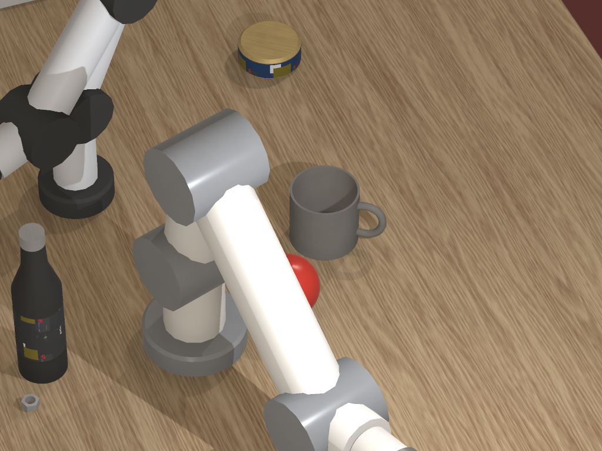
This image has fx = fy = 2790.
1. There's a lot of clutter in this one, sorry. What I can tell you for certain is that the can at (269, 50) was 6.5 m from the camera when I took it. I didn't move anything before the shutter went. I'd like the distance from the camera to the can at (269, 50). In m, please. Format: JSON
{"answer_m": 6.5}
